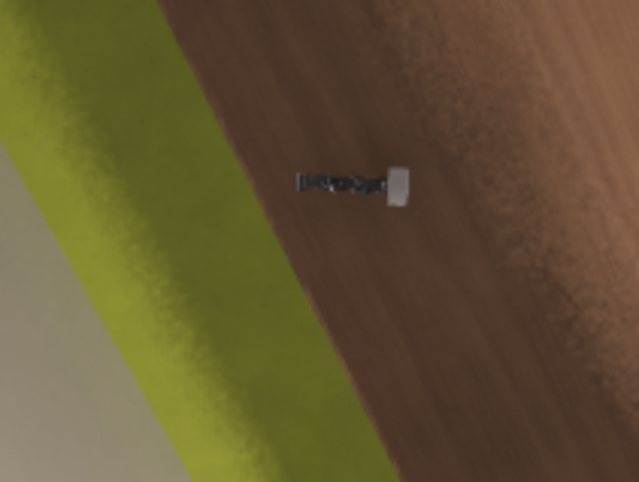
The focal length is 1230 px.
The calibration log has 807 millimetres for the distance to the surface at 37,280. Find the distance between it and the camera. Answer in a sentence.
I'll go with the given 807 millimetres.
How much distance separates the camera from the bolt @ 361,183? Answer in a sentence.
It's 317 millimetres away.
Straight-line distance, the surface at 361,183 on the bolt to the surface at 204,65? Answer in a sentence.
It comes to 50 millimetres.
